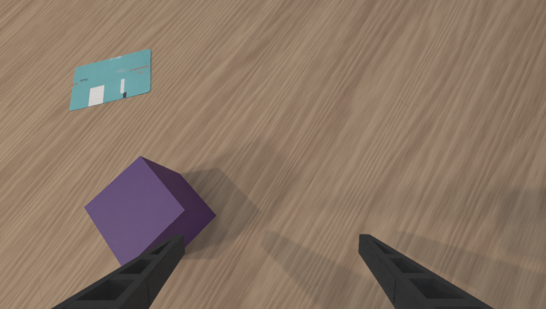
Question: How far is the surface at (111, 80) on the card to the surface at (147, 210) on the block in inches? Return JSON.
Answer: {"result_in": 6.8}

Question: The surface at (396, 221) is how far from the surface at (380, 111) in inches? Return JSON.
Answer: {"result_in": 3.3}

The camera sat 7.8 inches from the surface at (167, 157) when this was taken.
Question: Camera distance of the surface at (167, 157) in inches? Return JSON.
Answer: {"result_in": 7.8}

